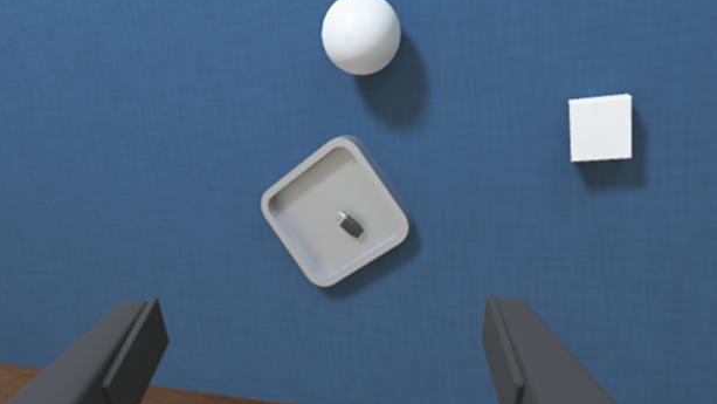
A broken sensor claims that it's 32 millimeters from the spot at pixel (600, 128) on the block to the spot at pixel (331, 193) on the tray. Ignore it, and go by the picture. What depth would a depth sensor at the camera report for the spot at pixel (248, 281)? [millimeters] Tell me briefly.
It's roughly 511 millimeters from the lens.
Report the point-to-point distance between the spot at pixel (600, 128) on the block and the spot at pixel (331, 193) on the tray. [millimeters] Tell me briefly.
About 216 millimeters.
